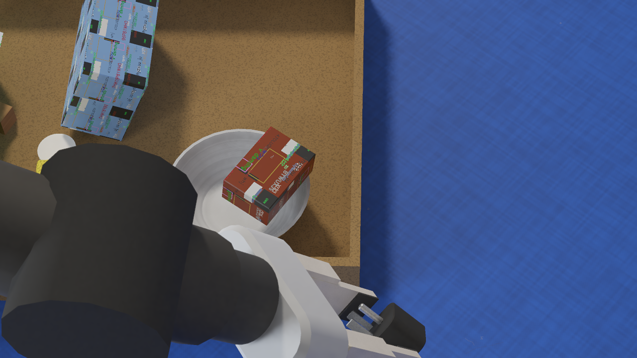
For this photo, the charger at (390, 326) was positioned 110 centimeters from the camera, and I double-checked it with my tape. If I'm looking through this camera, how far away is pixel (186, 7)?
190 centimeters
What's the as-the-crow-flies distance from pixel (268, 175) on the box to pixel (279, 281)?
63.7 centimeters
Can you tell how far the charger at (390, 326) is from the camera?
110 centimeters
